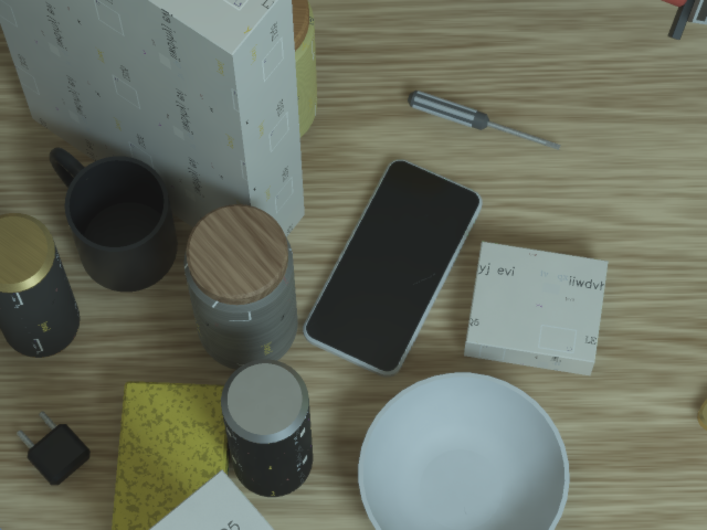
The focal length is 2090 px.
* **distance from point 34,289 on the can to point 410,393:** 0.25 m
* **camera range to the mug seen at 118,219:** 1.43 m
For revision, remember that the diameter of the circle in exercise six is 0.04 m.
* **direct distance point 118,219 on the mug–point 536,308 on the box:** 0.29 m
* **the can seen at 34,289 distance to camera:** 1.29 m
